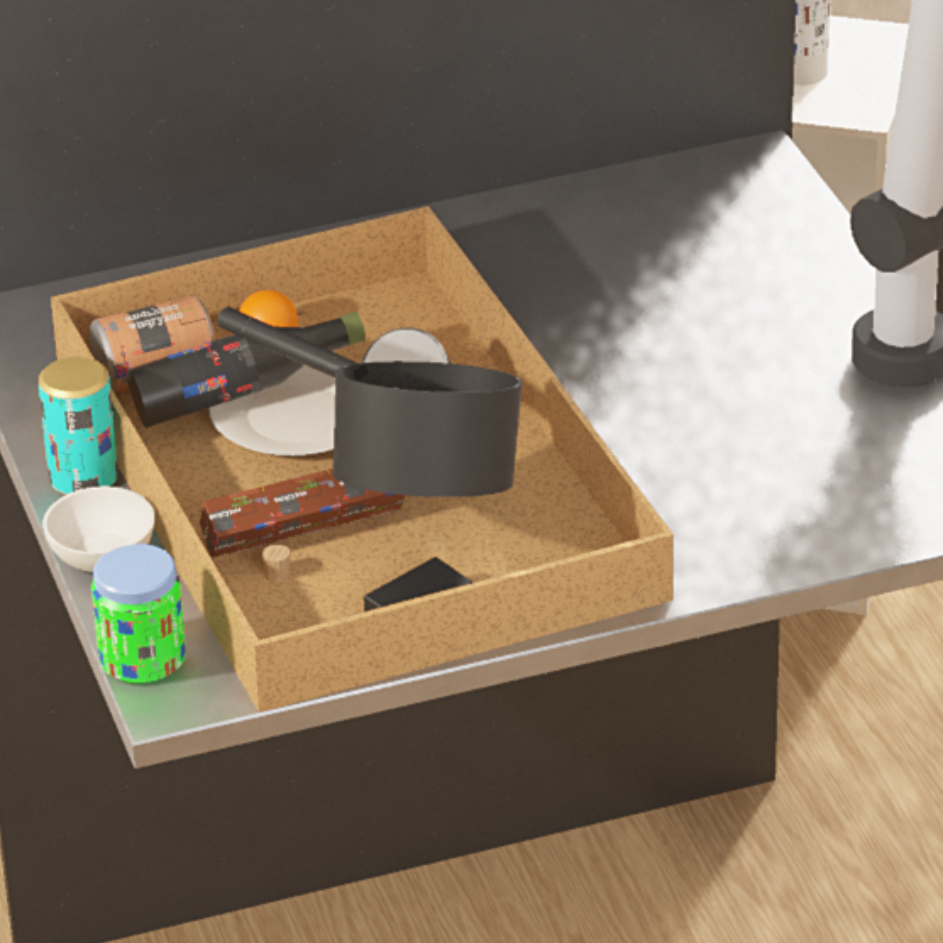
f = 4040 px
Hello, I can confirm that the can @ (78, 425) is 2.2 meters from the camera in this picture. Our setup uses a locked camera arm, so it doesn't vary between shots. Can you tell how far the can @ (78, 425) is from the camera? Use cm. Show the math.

Distance ≈ 220.0 cm (from the question)
So the depth is 220.0 cm.
